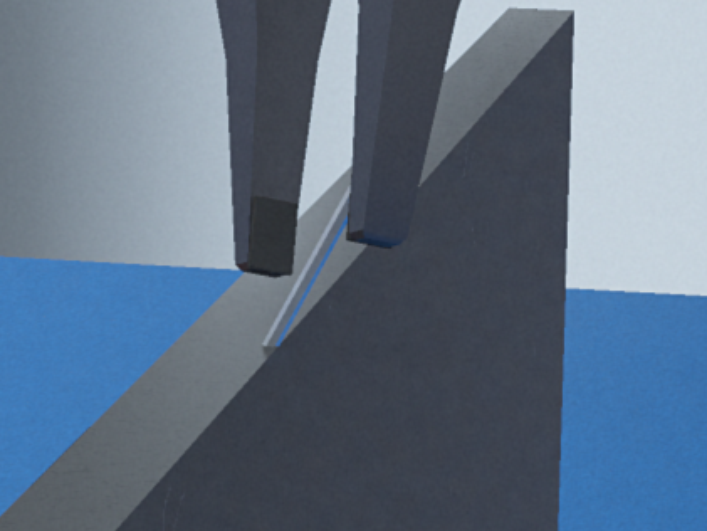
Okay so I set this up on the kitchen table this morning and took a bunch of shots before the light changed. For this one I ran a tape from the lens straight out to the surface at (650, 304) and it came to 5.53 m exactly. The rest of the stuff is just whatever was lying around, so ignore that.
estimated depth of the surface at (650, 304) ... 5.53 m
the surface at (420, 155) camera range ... 0.76 m
